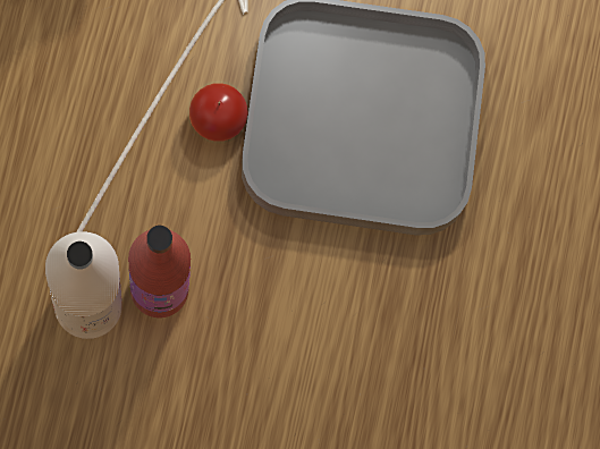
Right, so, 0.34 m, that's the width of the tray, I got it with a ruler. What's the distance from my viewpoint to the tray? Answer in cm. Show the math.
Real span ≈ 34.0 cm, as given
Edges: (251, 99), (477, 131)
Span in pixels = √((477 - 251)² + (131 - 99)²) = 228 px
Focal length ≈ 2130 px
Depth = focal length · real span / span in pixels = 2130 · 34.0 / 228 = 317.6 cm
